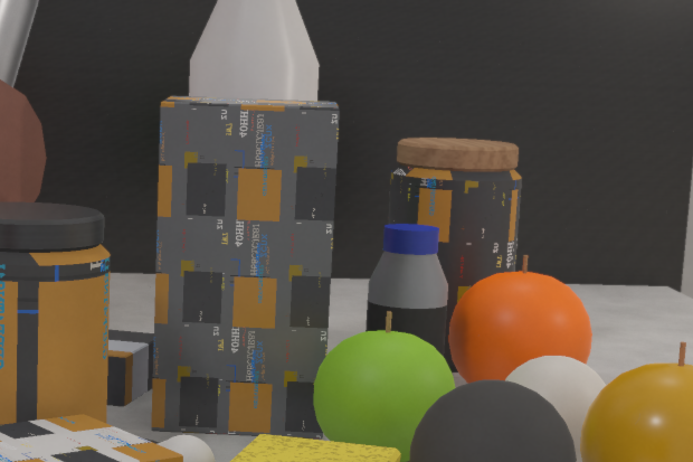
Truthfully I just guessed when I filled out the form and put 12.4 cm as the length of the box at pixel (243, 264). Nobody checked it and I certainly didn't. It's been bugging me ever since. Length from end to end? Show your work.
Distance ≈ 83.5 cm
Edge pixels: (234, 434), (250, 98)
Size in pixels = sqrt((250 - 234)^2 + (434 - 98)^2) = 336 px
Focal length ≈ 1650 px
Real size = distance * size in pixels / focal length = 83.5 * 336 / 1650 = 17.0 cm
